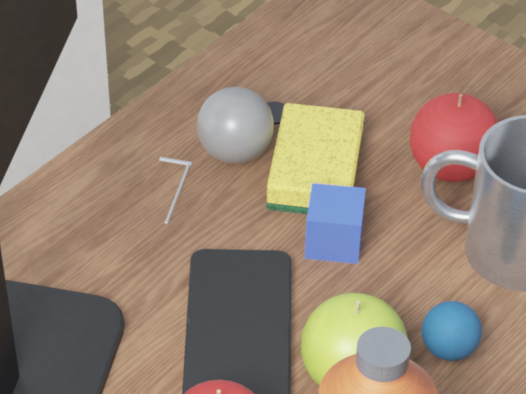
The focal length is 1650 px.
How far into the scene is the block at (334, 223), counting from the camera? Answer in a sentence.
Along the camera's viewing axis, the block at (334, 223) is 45 inches out.
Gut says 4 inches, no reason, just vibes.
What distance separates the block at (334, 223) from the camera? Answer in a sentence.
The distance between the lens and the block at (334, 223) is 45 inches.
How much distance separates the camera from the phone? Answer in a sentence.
The camera sees the phone at a depth of 44 inches.
